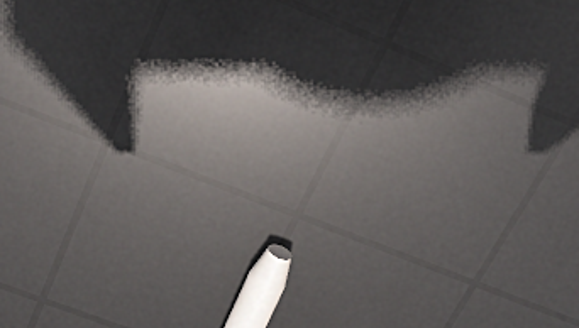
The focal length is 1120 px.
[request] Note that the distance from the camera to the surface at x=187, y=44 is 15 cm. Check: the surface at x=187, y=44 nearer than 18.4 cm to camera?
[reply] Yes
